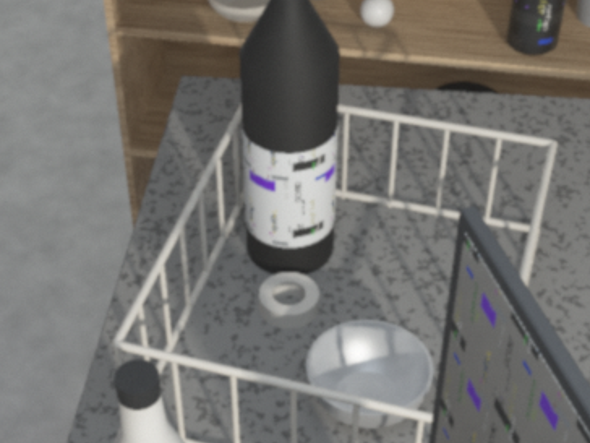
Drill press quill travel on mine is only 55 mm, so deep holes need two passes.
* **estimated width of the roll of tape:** 55 mm
